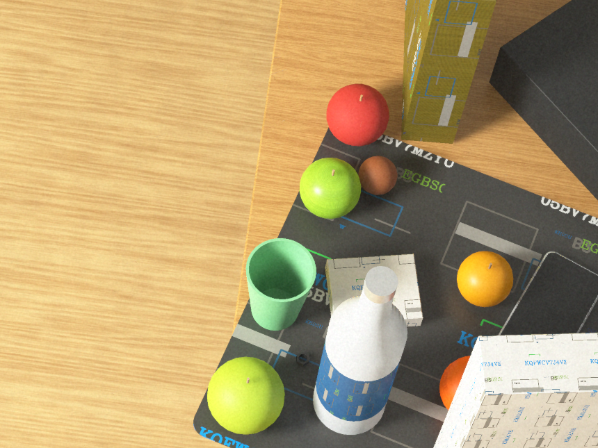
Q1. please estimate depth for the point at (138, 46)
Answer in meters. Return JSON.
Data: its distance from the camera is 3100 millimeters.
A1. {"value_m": 3.1}

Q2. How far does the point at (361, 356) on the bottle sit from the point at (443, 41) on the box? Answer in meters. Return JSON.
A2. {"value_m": 0.35}

